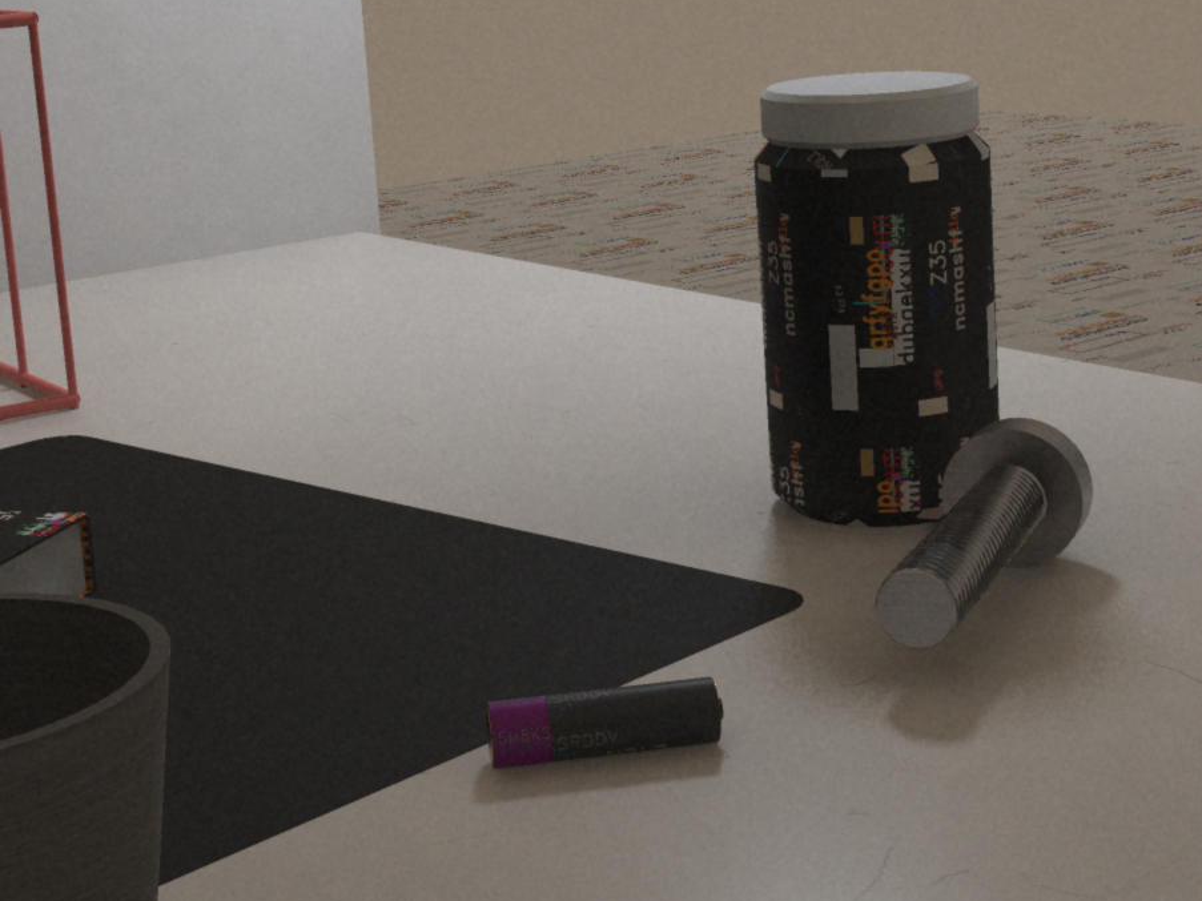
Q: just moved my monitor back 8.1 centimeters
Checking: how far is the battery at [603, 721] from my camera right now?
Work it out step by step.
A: Real size ≈ 5.1 cm
Opposite edges: (487, 736), (721, 708)
Apparent size = √((721 - 487)² + (736 - 708)²) = 236 px
Focal length ≈ 2360 px
Distance from the camera = focal length × real size / apparent size = 2360 × 5.1 / 236 = 51.0 cm
